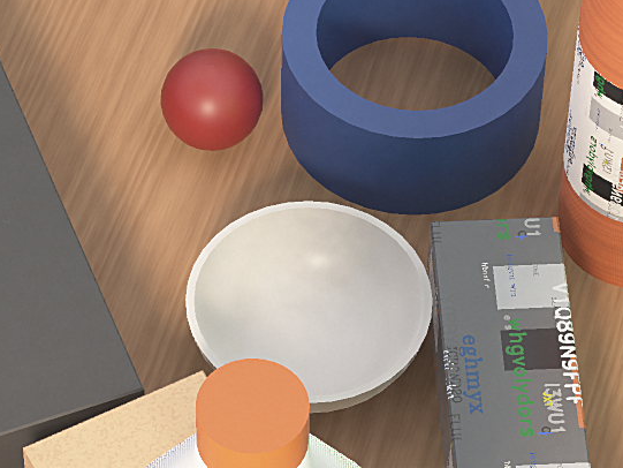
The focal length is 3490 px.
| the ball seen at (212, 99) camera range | 1.34 m |
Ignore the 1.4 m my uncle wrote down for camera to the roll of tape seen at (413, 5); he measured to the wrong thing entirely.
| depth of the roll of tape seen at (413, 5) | 1.39 m |
